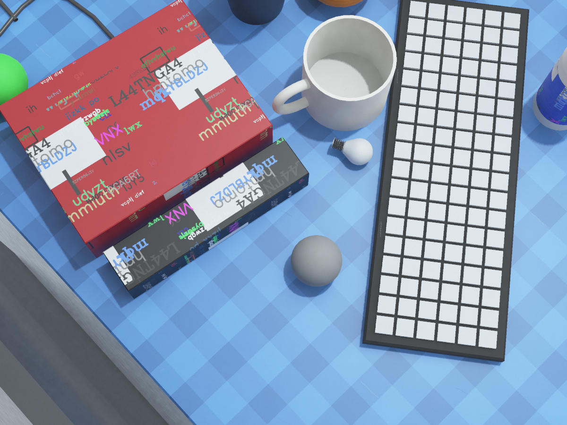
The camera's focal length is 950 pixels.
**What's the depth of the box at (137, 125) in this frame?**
88.1 cm.

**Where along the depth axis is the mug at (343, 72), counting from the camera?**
95.6 cm.

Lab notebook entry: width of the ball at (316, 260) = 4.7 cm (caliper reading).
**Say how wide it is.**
4.7 cm.

